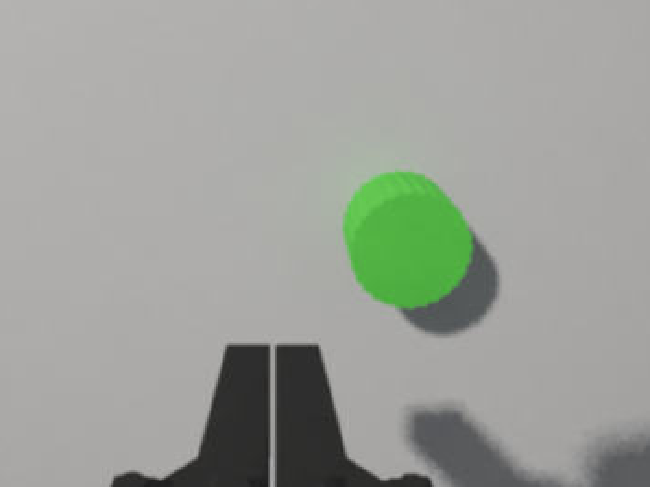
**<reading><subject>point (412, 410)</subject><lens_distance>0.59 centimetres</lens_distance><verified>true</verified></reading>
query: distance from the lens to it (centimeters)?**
Roughly 22.6 centimetres. The 0.59 centimetres figure must have the wrong number or unit.

